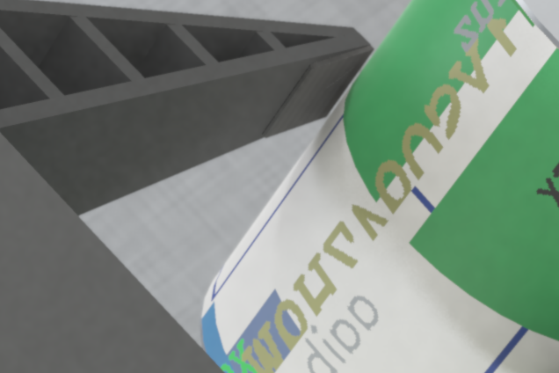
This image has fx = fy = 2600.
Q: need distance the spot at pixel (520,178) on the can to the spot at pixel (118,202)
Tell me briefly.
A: That's roughly 424 mm.
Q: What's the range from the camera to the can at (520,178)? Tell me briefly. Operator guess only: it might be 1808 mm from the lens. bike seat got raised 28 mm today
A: That's 433 mm.
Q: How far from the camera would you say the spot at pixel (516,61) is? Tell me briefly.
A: Roughly 429 mm from the viewpoint.
